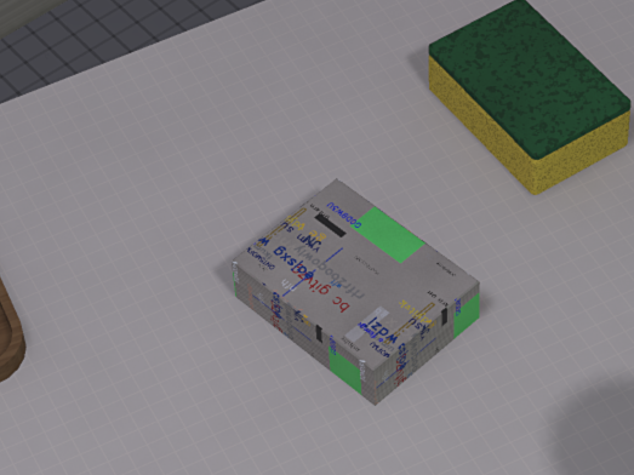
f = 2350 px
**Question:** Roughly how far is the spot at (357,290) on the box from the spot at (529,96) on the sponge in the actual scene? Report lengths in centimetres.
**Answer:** 13.9 cm

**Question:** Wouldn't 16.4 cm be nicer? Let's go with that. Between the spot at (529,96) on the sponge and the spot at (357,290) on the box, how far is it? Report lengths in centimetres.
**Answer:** 13.9 cm

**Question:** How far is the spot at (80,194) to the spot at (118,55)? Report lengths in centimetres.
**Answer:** 9.6 cm

